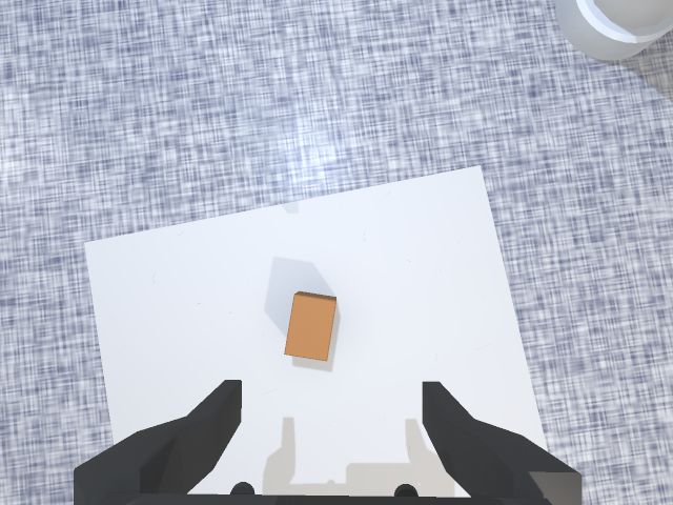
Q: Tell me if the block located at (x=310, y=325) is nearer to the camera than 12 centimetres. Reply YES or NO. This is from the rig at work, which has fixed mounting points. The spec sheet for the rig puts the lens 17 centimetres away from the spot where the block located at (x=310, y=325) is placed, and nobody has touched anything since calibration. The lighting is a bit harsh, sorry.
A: NO
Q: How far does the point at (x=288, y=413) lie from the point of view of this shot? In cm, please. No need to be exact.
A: ~19 centimetres
